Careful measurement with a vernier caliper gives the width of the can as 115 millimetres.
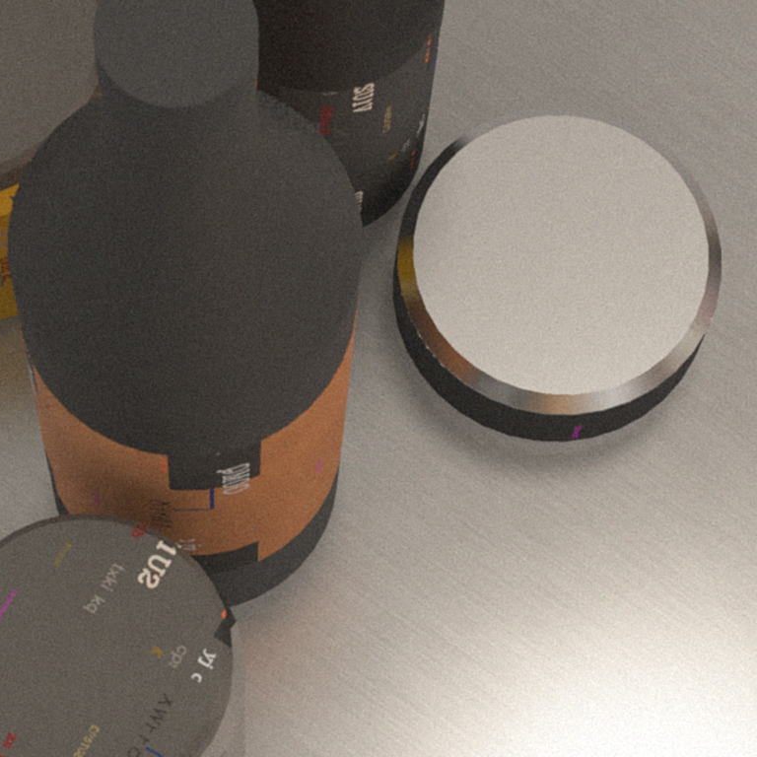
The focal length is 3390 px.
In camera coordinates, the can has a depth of 1202 millimetres.
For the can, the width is 115 millimetres.
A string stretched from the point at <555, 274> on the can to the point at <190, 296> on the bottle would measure 295 millimetres.
